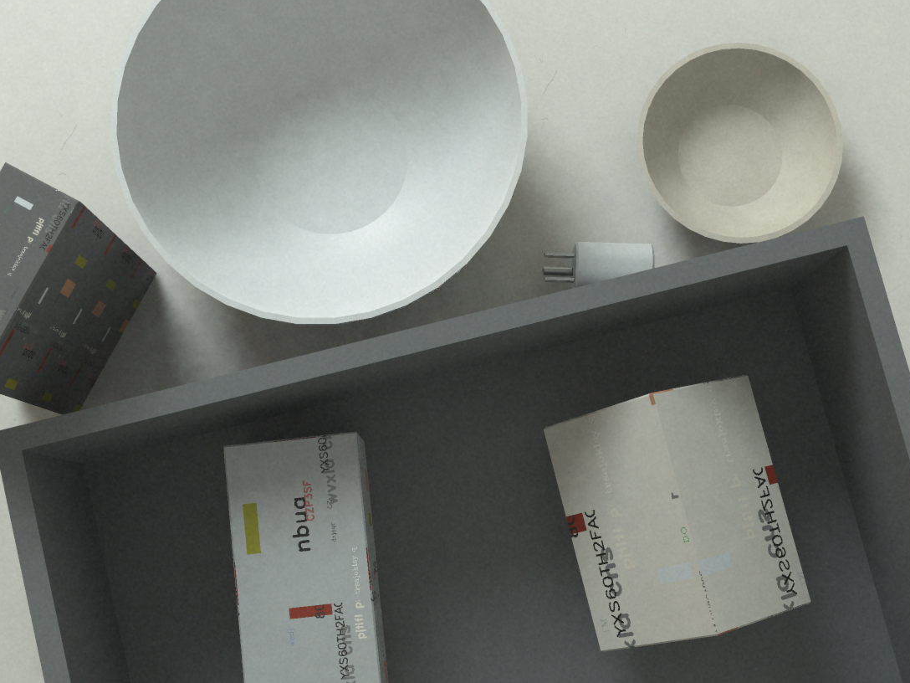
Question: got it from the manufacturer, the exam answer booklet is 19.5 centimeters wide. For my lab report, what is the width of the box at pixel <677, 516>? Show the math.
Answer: Depth ≈ 73.9 cm
Endpoints: (573, 545), (779, 487)
Apparent size = √((779 - 573)² + (545 - 487)²) = 214 px
Focal length ≈ 1550 px
Physical size = depth × apparent size / focal length = 73.9 × 214 / 1550 = 10.2 cm
